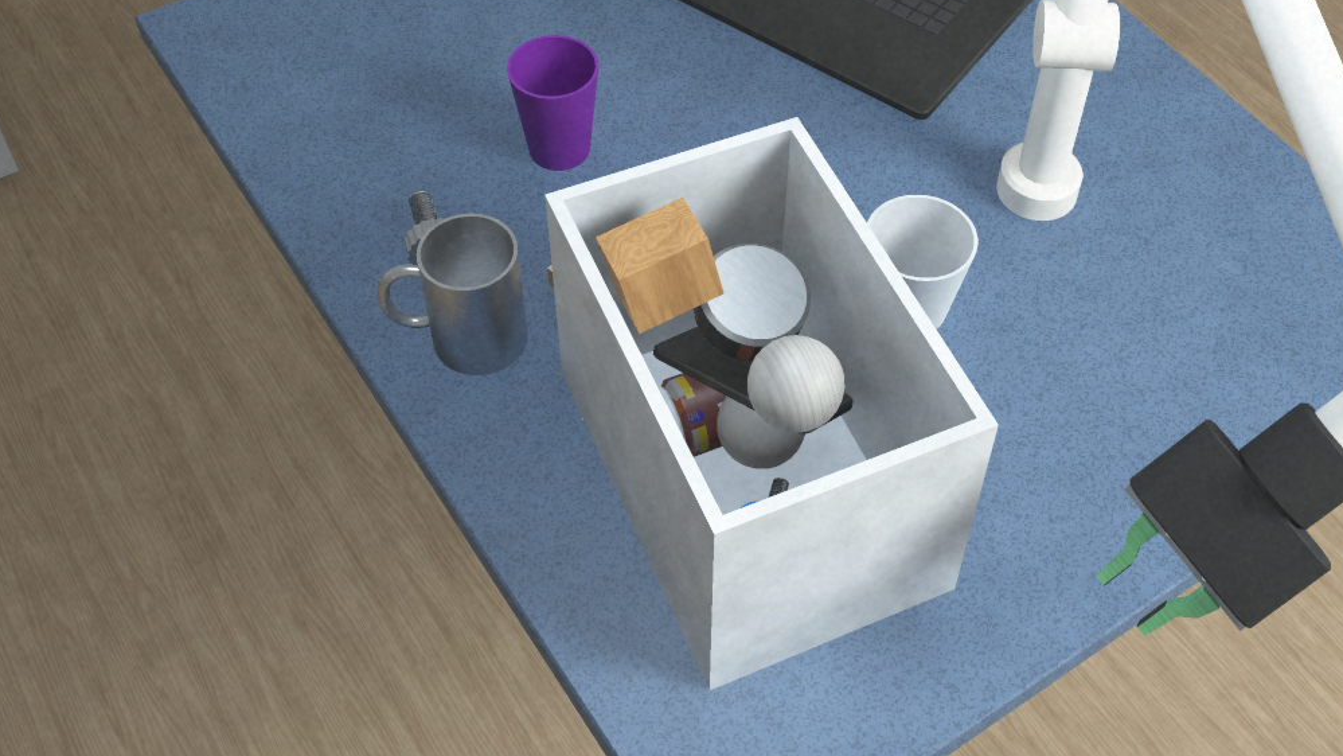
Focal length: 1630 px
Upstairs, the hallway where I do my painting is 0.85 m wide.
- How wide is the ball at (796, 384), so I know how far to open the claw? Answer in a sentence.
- The physical width of the ball at (796, 384) comes out to 0.065 m.
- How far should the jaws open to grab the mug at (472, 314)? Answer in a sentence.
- Edge to edge, the mug at (472, 314) spans 0.12 m.
